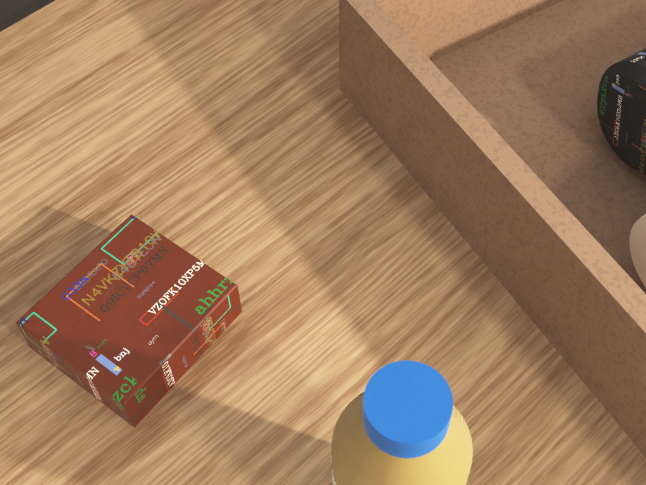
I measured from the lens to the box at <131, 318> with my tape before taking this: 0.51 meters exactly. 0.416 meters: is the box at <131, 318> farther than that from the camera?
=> Yep
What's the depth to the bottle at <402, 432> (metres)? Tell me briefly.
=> 0.349 meters from the camera.
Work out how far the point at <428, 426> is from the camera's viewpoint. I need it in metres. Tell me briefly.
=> Depth: 0.35 meters.
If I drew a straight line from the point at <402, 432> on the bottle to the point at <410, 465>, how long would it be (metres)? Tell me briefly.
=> 0.022 meters
